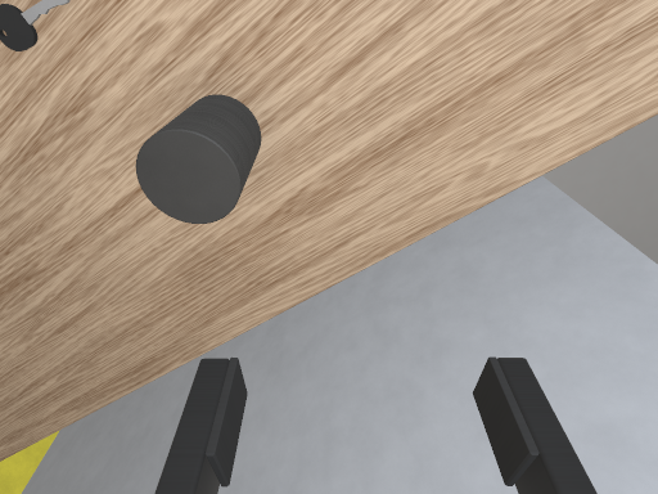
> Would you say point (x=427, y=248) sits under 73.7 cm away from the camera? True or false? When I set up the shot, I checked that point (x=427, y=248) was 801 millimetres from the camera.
false
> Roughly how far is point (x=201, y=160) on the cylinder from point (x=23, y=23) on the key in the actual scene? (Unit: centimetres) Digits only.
14.7
